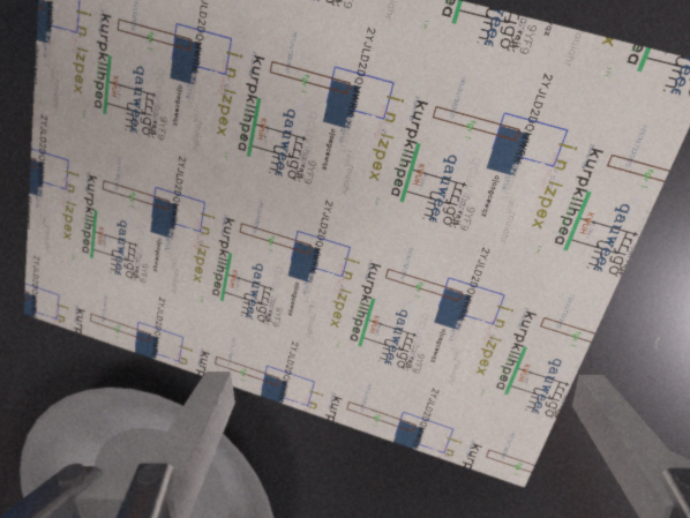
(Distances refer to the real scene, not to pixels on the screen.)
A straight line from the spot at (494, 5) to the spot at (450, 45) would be 1 in long.
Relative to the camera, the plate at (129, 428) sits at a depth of 11 in.
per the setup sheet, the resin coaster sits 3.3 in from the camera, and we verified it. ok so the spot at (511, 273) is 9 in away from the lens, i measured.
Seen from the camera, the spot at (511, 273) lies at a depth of 9 in.
